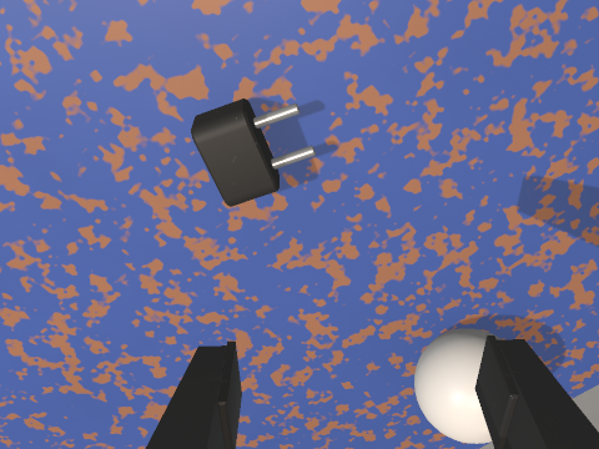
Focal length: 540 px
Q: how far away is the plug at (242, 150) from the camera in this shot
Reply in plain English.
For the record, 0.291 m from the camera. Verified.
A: Depth: 0.291 m.
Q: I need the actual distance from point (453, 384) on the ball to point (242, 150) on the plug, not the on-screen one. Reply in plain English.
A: I get 0.205 m.
